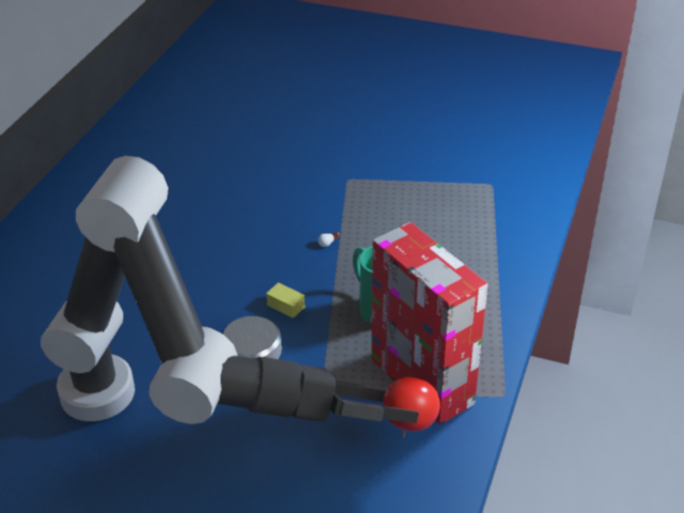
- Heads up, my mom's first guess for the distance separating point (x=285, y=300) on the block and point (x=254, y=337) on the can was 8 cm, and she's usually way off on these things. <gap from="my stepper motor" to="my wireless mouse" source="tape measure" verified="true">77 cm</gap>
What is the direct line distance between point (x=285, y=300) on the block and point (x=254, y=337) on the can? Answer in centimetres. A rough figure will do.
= 10
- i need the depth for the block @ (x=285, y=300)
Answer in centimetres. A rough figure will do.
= 155
